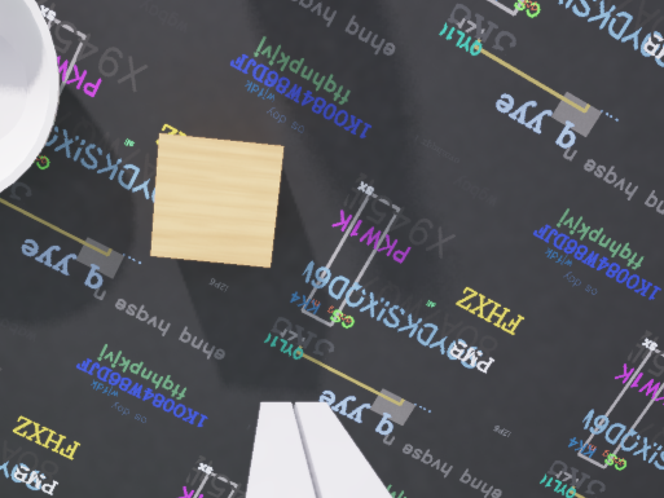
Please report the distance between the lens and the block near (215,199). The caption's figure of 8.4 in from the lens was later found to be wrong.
Approximately 7.2 in
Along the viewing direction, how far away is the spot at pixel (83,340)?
Approximately 8.9 in
